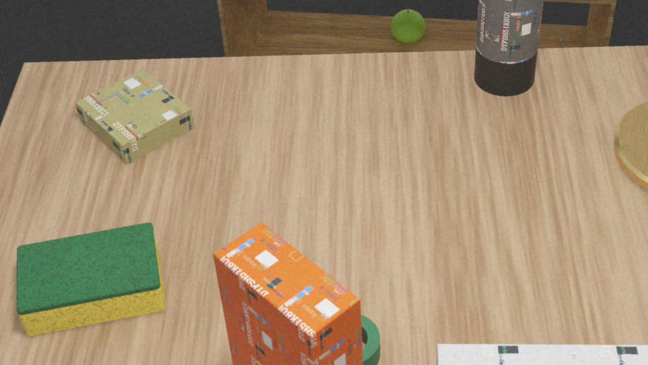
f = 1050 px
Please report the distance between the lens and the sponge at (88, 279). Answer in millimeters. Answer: 836mm
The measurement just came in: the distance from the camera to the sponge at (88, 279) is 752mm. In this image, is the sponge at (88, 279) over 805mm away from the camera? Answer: no
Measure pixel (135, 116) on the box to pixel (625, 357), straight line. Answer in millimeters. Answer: 465mm
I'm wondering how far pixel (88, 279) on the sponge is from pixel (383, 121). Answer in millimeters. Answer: 298mm
